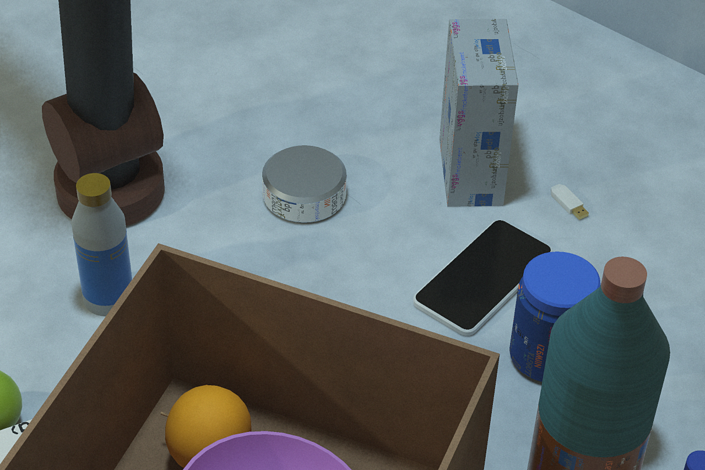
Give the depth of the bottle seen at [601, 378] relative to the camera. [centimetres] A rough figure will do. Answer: 109 cm
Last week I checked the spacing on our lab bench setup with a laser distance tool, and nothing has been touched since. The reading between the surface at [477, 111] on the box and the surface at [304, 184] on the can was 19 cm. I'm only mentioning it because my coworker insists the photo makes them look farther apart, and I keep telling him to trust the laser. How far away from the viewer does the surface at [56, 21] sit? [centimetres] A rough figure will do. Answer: 176 cm
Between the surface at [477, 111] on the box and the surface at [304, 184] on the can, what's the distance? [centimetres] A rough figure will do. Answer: 19 cm
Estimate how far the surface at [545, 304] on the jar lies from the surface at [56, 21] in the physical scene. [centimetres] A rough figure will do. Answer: 73 cm
